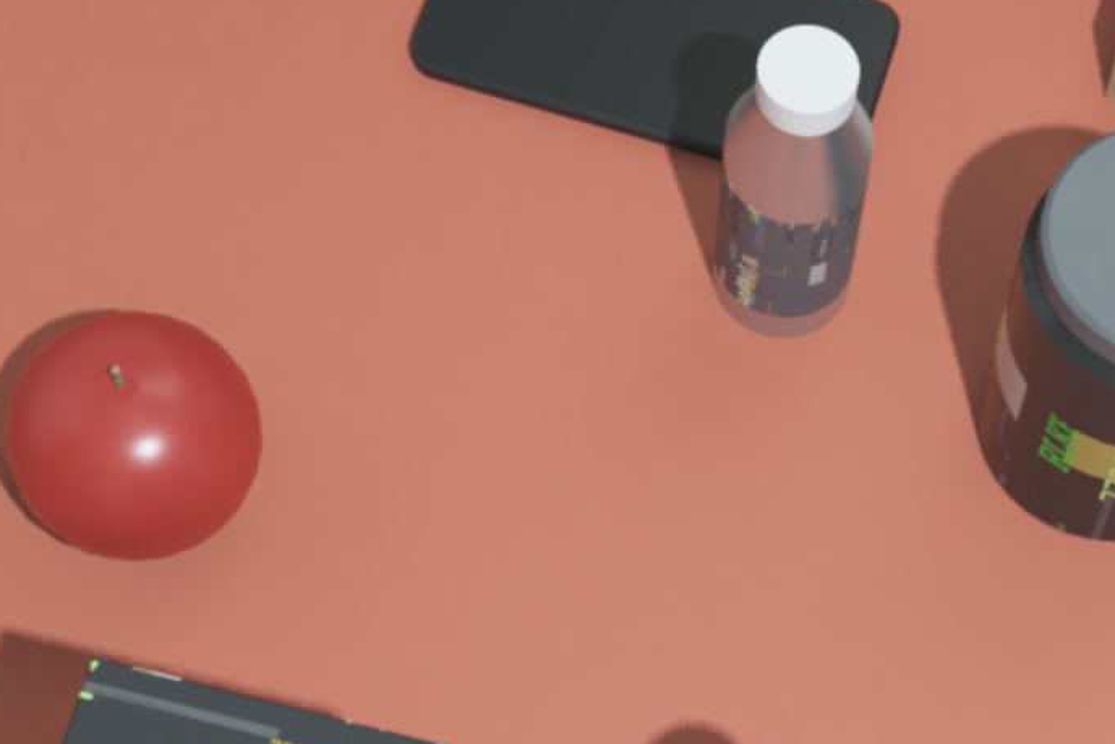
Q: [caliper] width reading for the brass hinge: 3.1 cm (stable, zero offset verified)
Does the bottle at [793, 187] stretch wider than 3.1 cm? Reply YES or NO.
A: YES.
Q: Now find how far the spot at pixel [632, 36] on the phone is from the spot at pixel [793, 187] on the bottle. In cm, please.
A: 14.6
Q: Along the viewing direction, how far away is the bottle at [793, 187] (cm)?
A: 96.6
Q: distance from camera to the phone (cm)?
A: 108.3
